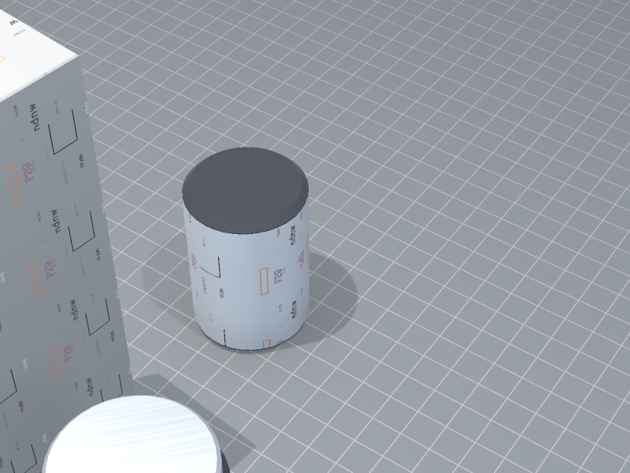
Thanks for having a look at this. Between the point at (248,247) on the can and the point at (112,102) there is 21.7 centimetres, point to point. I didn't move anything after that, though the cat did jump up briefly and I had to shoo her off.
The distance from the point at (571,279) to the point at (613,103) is 14.5 centimetres.
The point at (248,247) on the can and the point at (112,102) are 21.7 centimetres apart.
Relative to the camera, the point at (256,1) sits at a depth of 76.3 centimetres.
